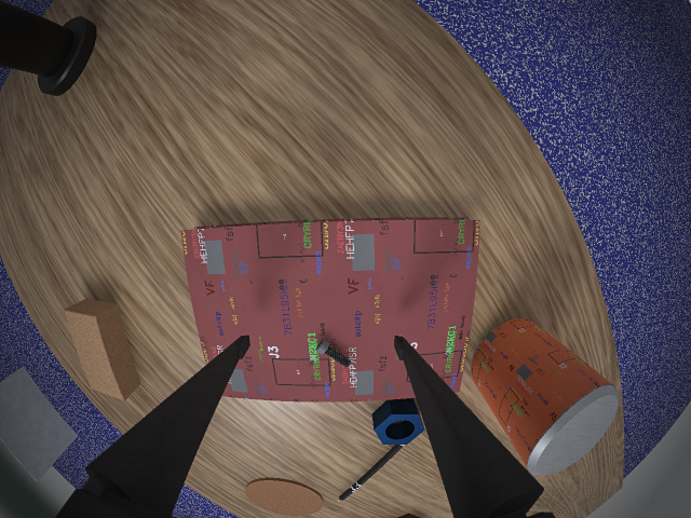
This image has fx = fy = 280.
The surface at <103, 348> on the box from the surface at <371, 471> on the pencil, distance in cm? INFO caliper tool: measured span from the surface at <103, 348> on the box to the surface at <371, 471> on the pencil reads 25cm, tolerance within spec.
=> Straight line: 25 centimeters.
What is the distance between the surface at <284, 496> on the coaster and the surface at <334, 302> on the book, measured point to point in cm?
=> It comes to 24.4 centimeters.
